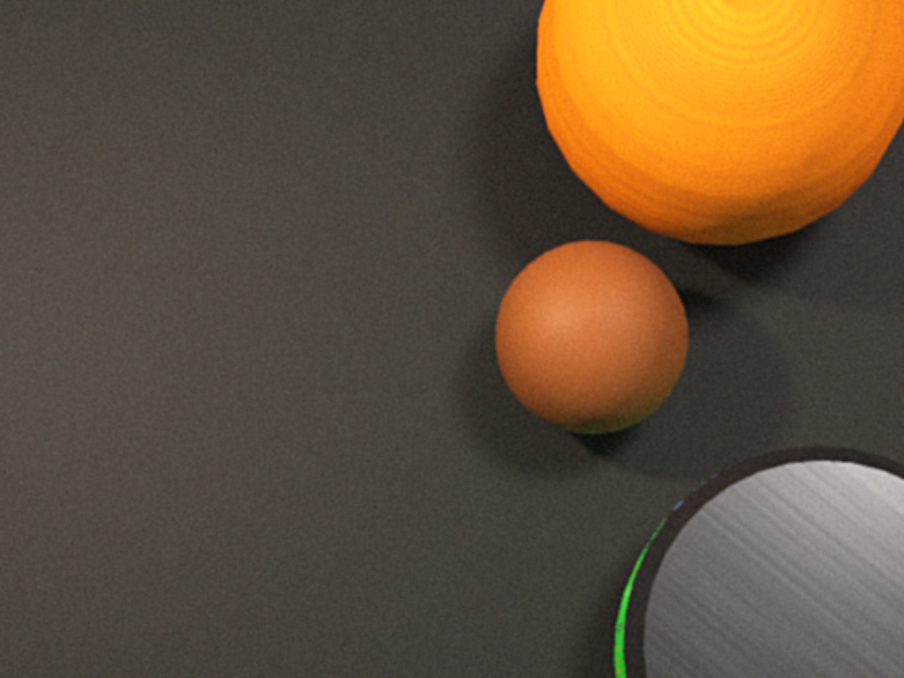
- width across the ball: 4 centimetres
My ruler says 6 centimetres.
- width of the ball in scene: 6 centimetres
